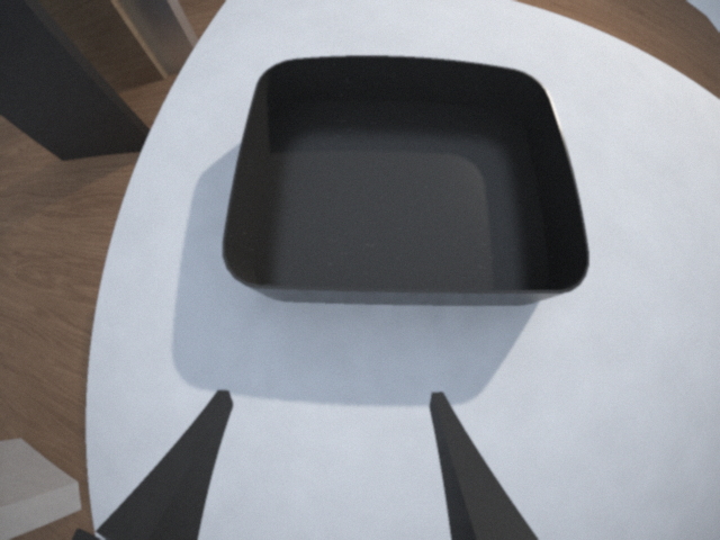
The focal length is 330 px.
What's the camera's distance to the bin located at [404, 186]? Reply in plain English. The depth is 10.8 inches.
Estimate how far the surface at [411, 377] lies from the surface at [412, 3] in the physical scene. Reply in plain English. I get 18.1 inches.
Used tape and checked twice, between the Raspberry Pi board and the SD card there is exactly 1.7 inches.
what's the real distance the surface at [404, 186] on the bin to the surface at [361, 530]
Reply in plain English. Roughly 11.6 inches in a straight line.
